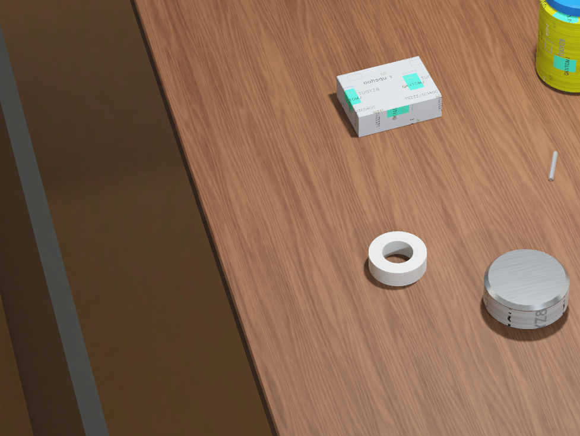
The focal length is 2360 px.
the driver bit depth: 2.5 m
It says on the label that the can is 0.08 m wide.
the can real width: 0.08 m
